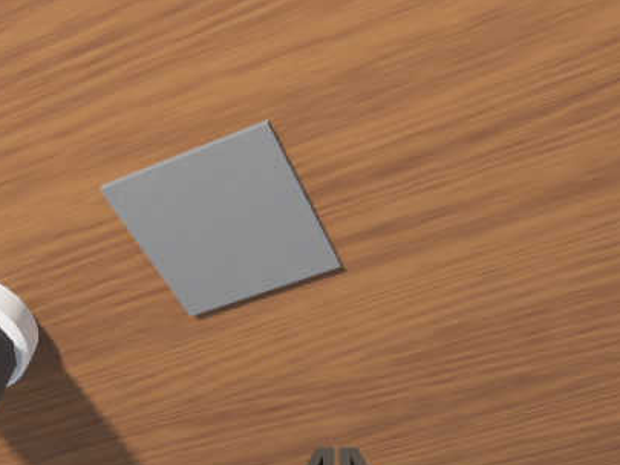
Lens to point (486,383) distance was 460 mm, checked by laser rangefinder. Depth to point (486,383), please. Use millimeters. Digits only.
460
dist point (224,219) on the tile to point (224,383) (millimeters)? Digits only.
146
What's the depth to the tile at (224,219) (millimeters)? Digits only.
370
